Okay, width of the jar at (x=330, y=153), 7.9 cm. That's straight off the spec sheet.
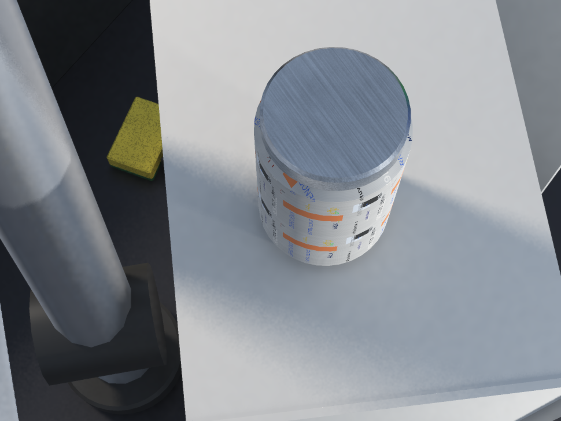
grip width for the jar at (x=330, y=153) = 7.9 cm.
